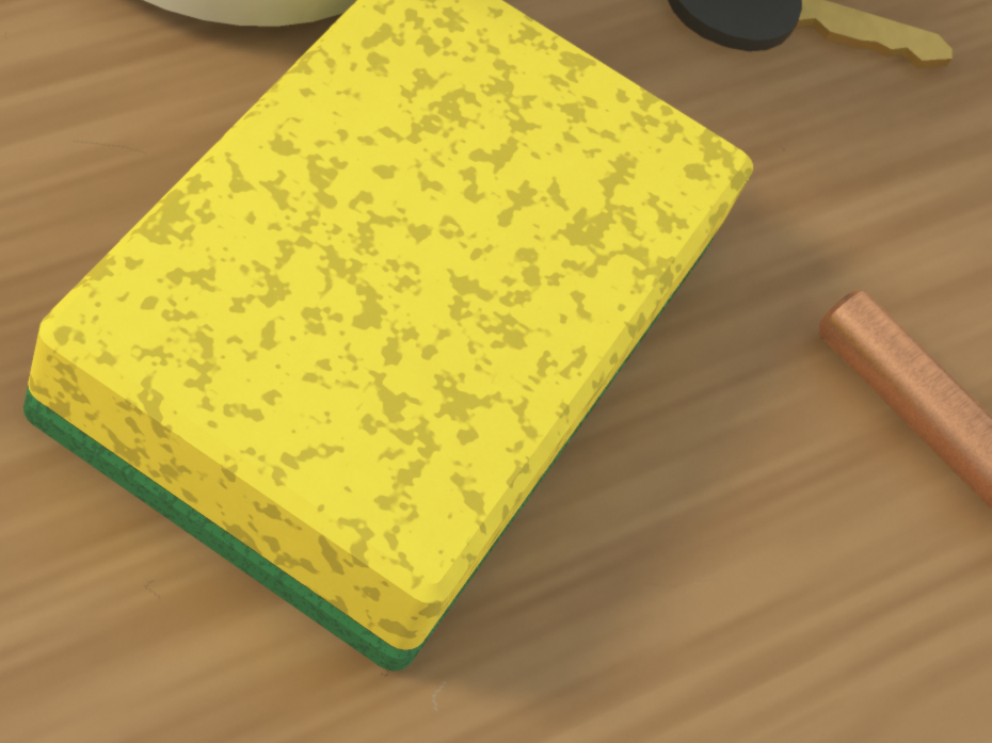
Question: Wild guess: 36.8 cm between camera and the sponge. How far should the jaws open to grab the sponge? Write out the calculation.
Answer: Distance ≈ 34.1 cm
Opposite edges: (203, 156), (580, 425)
Span in the image = √((580 - 203)² + (425 - 156)²) = 463 px
Focal length ≈ 2220 px
Physical span = distance · span in the image / focal length = 34.1 · 463 / 2220 = 7.1 cm
